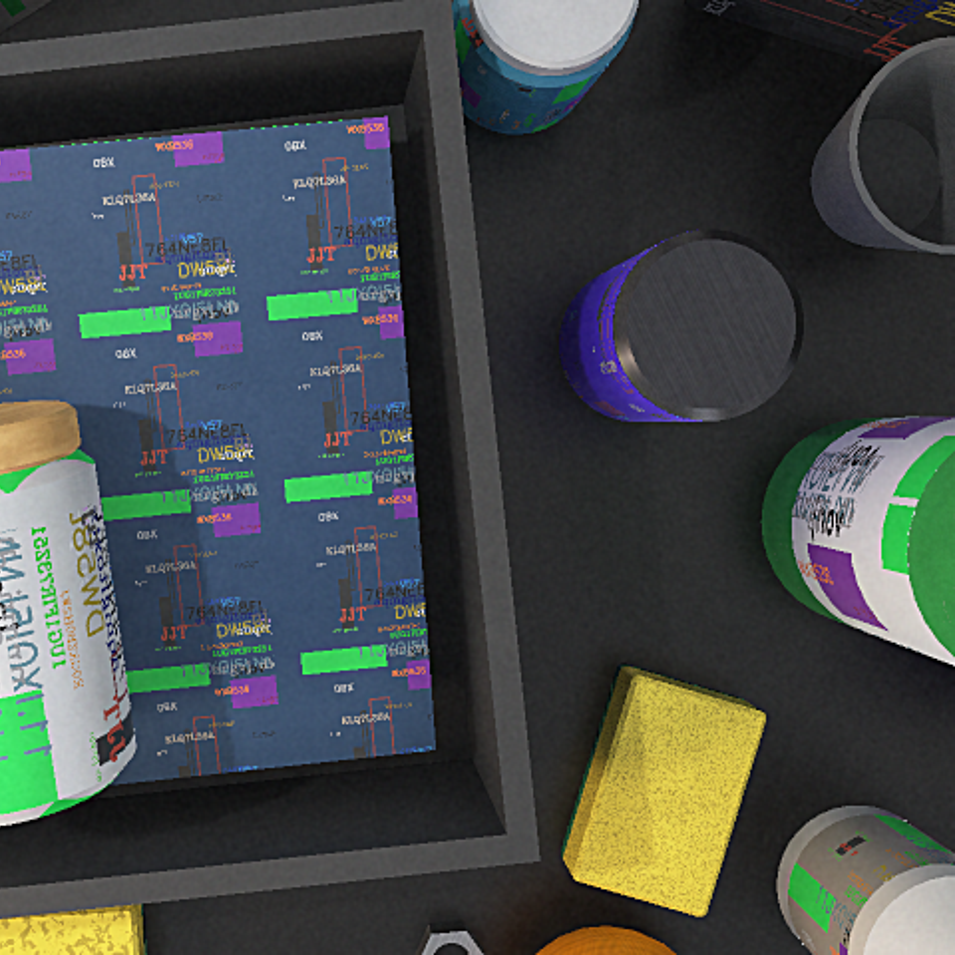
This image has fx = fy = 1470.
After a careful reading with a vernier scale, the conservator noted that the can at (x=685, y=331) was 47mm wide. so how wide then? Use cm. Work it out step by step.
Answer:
Actual span = 4.7 cm (your figure)
Answer: 4.7 cm
